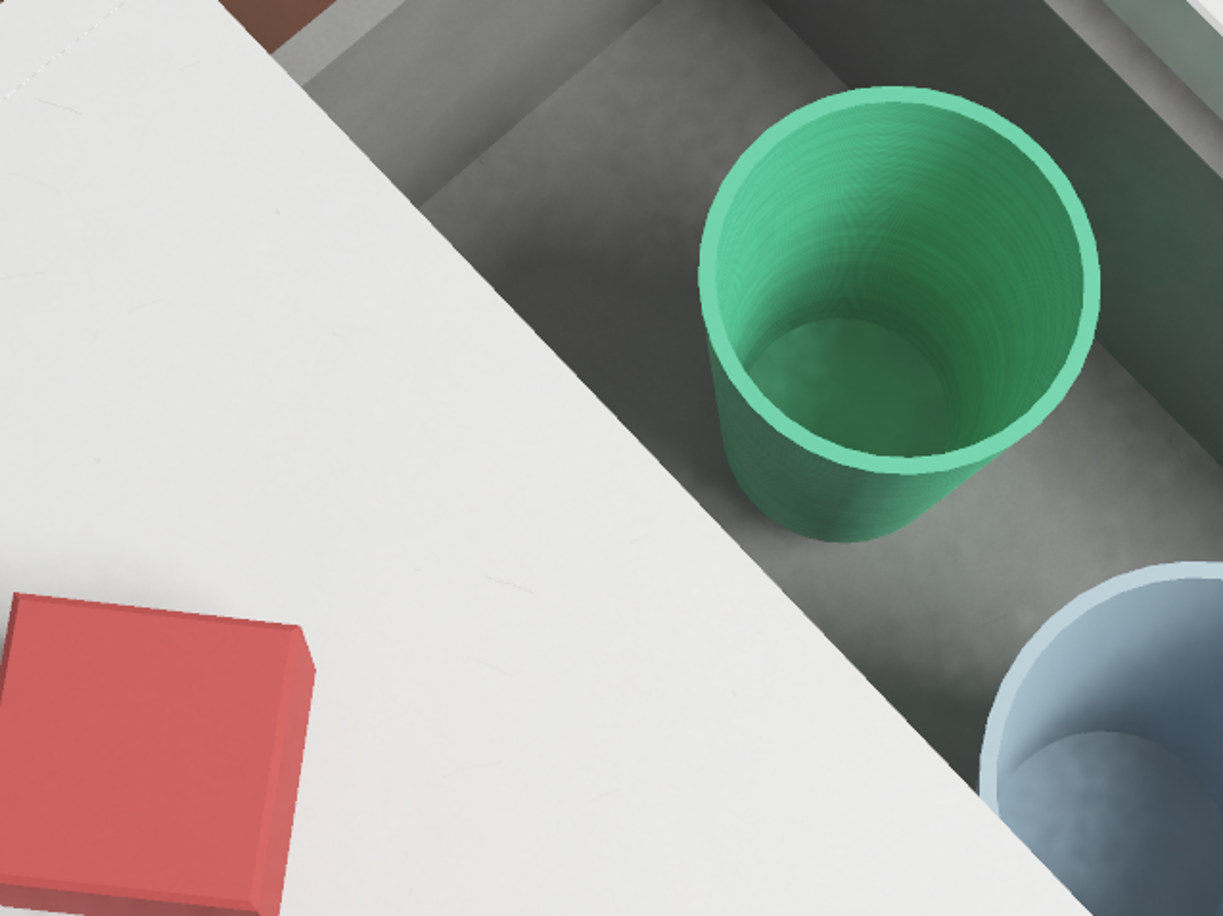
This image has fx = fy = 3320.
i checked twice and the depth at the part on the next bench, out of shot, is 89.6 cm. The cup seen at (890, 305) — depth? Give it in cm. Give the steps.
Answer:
Real size ≈ 8.1 cm
Endpoints: (719, 418), (1053, 161)
Size in the image = sqrt((1053 - 719)^2 + (418 - 161)^2) = 421 px
Depth = focal length * real size / size in the image = 3320 * 8.1 / 421 = 63.9 cm
